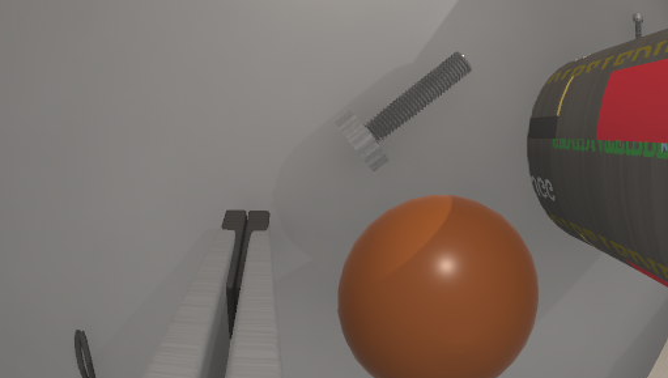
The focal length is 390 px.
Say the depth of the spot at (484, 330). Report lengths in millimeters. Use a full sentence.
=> The distance between the lens and the spot at (484, 330) is 75mm.
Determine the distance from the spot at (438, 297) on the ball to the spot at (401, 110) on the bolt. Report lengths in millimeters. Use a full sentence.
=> A straight line from the spot at (438, 297) on the ball to the spot at (401, 110) on the bolt would be 58mm long.
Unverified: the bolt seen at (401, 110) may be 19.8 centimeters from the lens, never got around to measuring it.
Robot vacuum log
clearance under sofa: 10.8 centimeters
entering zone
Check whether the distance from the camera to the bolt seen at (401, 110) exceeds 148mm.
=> nope
